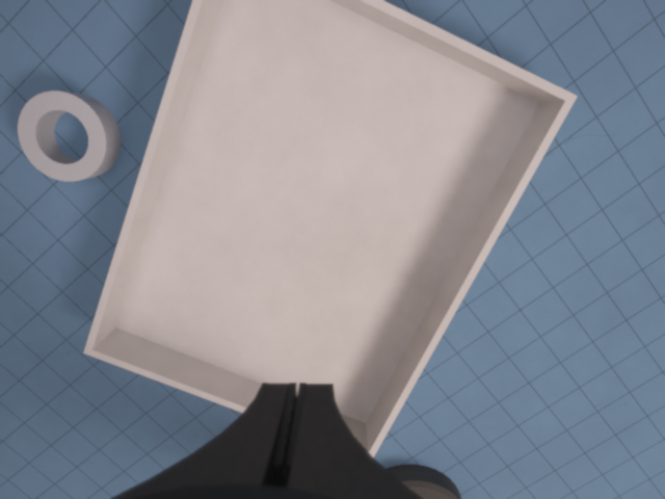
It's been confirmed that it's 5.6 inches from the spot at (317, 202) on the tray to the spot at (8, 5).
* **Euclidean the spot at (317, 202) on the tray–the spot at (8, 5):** 5.6 inches
